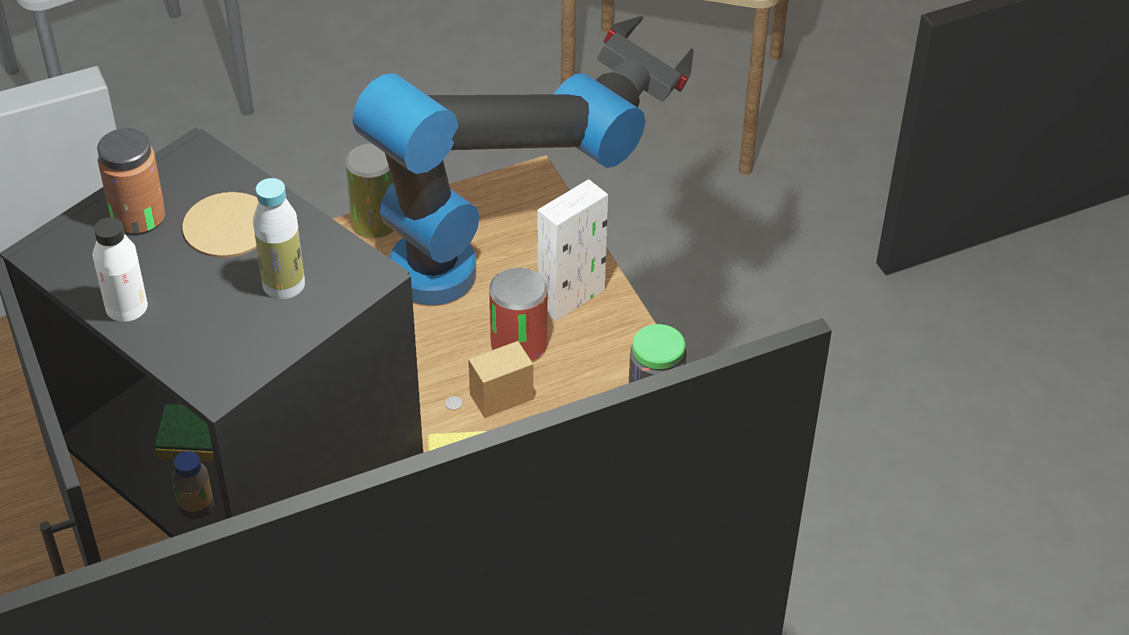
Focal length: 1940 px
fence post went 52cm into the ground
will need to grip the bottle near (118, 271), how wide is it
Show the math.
Distance ~ 206.1 cm
Edges: (97, 273), (139, 264)
Span in pixels = sqrt((139 - 97)**2 + (273 - 264)**2) = 43 px
True span = distance * span in pixels / focal length = 206.1 * 43 / 1940 = 4.6 cm
